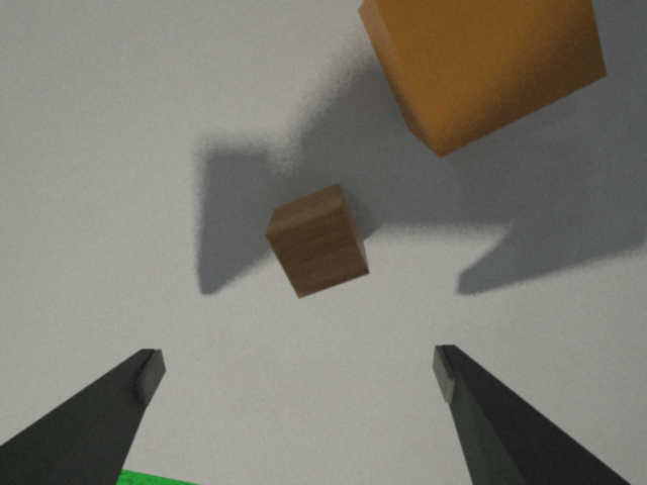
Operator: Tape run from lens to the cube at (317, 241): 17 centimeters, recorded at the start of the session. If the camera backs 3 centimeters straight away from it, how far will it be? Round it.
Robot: 20 centimeters
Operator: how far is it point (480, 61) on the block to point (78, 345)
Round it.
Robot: about 26 centimeters
